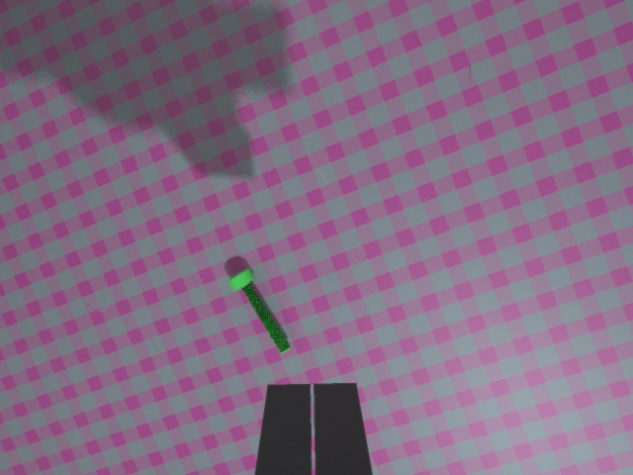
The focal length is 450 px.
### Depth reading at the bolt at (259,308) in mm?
207 mm

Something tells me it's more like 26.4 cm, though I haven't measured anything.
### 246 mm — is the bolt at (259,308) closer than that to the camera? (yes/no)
yes

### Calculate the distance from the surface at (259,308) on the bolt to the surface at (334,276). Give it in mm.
38 mm

